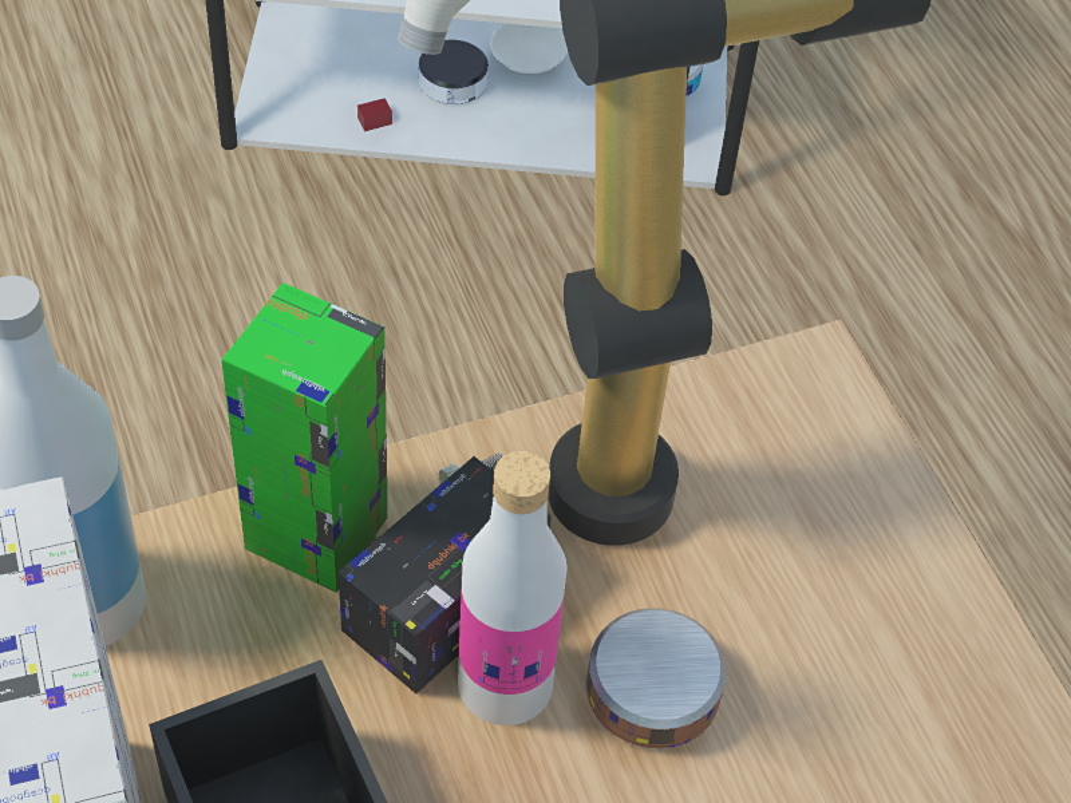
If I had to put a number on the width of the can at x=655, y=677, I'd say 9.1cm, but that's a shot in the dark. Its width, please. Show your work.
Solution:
Depth ≈ 120.4 cm
Edge pixels: (589, 665), (722, 691)
Span in pixels = √((722 - 589)² + (691 - 665)²) = 136 px
Focal length ≈ 1960 px
Real span = depth · span in pixels / focal length = 120.4 · 136 / 1960 = 8.4 cm
